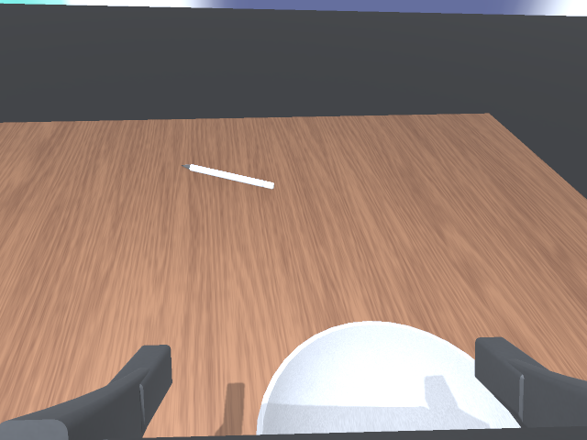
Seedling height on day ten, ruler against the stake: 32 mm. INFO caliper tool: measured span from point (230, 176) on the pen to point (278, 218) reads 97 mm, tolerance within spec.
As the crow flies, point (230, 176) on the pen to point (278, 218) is 97 mm.
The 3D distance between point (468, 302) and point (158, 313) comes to 296 mm.
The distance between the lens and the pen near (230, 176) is 546 mm.
